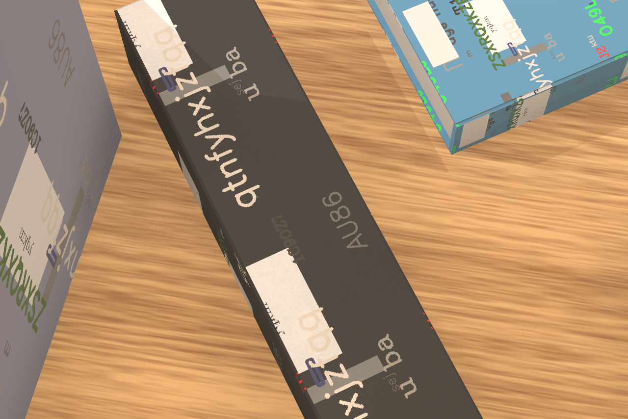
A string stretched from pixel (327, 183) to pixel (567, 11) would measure 0.1 metres.
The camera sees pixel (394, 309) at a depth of 0.39 metres.
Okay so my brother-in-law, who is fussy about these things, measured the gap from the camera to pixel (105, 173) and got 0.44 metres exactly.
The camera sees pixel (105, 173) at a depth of 0.44 metres.
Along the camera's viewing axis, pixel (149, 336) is 0.42 metres out.
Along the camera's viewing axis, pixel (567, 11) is 0.44 metres out.
